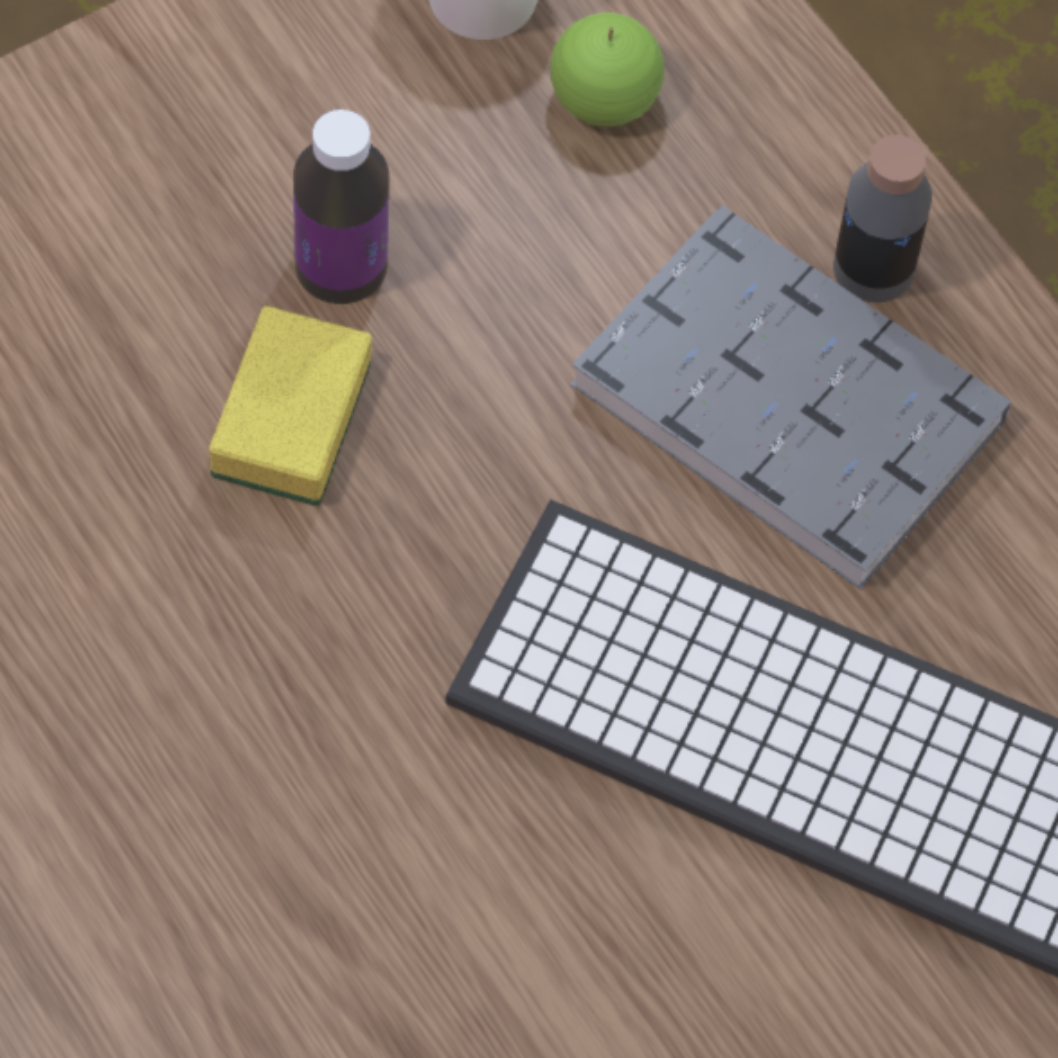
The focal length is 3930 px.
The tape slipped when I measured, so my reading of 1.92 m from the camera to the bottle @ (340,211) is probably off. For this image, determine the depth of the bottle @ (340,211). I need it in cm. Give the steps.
Actual size ≈ 5.1 cm
Edge pixels: (294, 206), (387, 206)
Size in pixels = 387 - 294 = 93 px
Distance = focal length × actual size / size in pixels = 3930 × 5.1 / 93 = 215.5 cm
